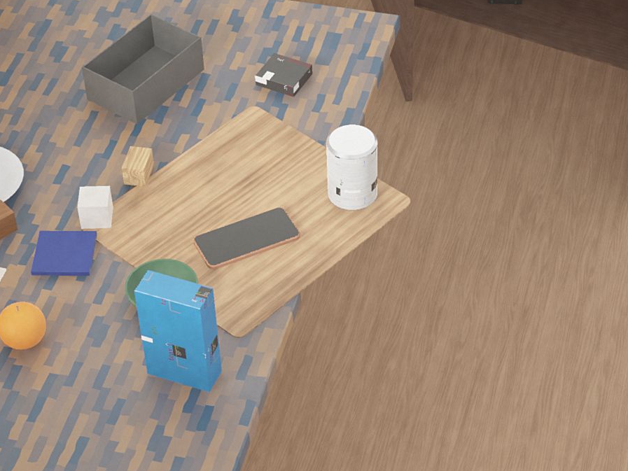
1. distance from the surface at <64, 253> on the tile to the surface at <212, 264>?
About 0.22 meters
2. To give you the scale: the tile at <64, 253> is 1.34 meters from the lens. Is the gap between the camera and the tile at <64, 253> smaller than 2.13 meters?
Yes
